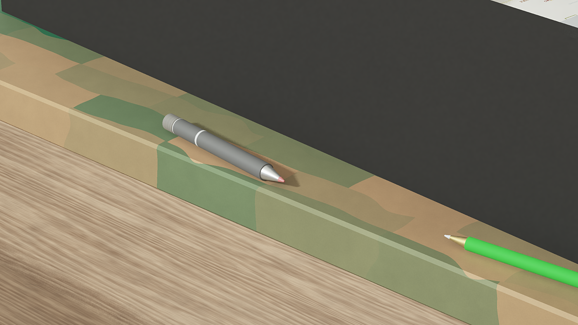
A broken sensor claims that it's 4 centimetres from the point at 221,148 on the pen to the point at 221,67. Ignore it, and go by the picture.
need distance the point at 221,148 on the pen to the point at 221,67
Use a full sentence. From the point at 221,148 on the pen to the point at 221,67 it is 8.2 centimetres.
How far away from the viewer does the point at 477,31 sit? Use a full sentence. The camera sees the point at 477,31 at a depth of 80 centimetres.
